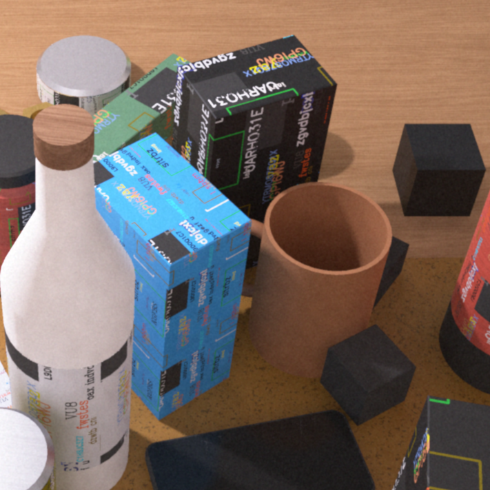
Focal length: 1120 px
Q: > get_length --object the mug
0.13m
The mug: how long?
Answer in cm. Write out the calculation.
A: Physical size ≈ 13.0 cm, as given
Answer: 13.0 cm
